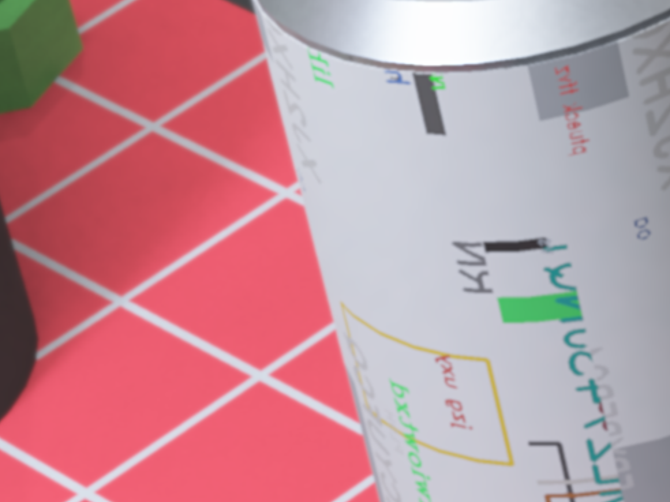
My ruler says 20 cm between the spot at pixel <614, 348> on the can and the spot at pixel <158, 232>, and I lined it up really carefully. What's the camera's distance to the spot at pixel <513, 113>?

46.2 cm

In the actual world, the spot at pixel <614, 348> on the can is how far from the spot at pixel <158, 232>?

20 cm

